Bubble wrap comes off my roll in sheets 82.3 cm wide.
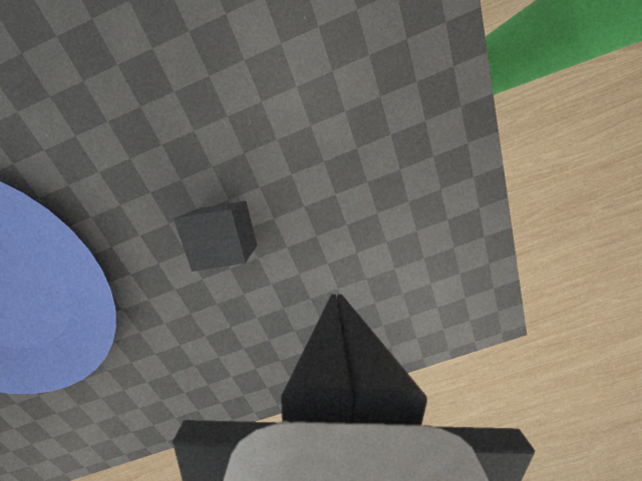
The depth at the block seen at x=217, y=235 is 19.1 cm.
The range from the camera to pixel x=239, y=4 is 18.3 cm.
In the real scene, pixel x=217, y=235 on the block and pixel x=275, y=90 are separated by 12.7 cm, point to point.
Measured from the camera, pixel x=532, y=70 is 31.6 cm away.
